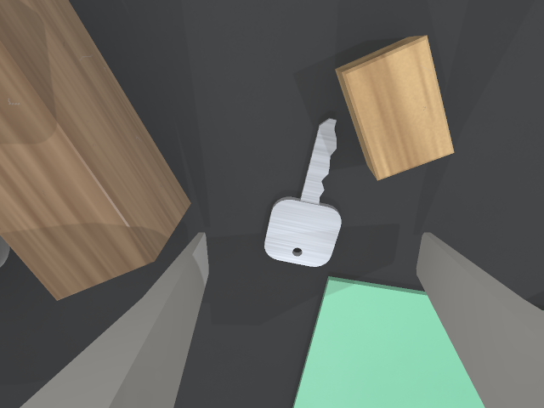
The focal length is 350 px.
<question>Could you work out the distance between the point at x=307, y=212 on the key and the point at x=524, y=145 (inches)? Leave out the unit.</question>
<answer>3.2</answer>
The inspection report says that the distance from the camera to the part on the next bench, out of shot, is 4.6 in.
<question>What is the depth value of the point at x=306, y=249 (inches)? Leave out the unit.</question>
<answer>5.6</answer>
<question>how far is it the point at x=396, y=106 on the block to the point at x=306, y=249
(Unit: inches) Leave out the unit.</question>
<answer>2.6</answer>
